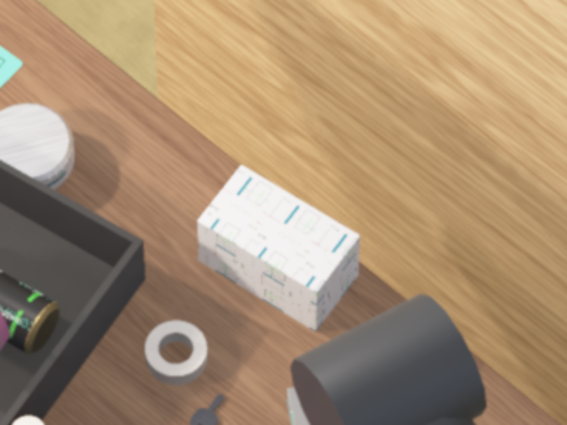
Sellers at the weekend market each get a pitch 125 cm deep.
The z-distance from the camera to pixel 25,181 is 327 cm.
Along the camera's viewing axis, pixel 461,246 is 382 cm out.
